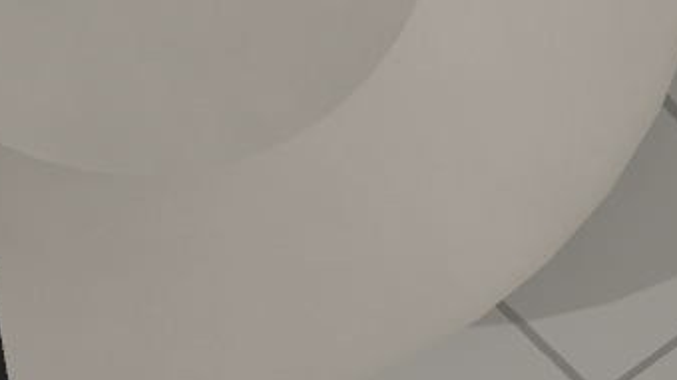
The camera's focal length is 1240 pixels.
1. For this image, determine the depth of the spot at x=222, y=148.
19.9 cm.
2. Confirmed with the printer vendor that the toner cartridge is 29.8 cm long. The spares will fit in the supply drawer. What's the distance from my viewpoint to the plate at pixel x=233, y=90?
19.5 cm.
